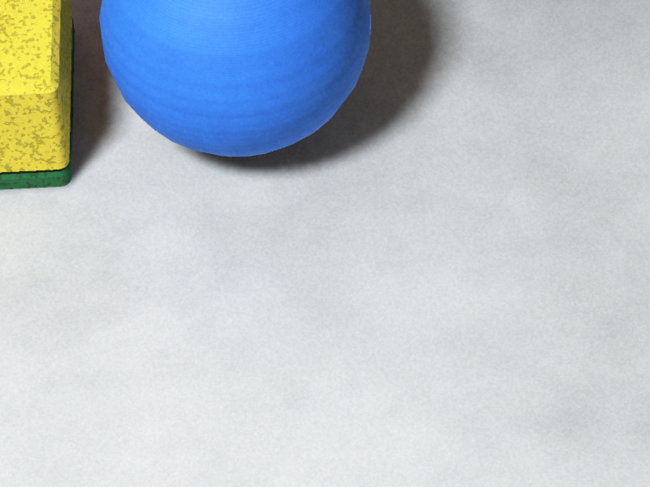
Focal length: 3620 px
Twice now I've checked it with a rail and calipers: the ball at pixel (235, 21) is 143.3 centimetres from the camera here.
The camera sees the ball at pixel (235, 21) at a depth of 143.3 centimetres.
